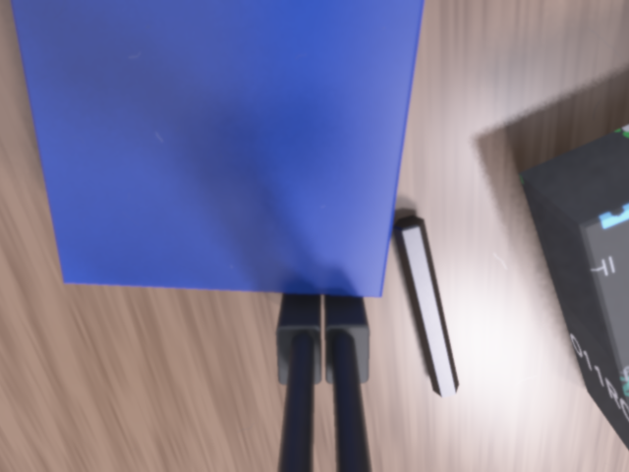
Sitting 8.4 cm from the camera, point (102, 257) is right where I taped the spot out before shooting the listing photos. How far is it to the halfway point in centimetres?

4.2 cm

